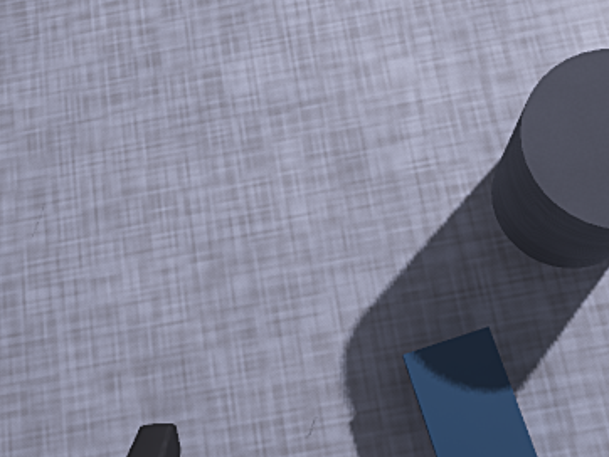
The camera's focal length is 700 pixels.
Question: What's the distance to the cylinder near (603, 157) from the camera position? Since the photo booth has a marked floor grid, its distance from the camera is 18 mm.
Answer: Roughly 18 cm. The 18 mm figure must have the wrong number or unit.

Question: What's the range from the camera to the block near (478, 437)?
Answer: 21 cm.

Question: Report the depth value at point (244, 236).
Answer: 25 cm.

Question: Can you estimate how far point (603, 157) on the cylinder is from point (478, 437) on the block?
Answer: 9 cm.

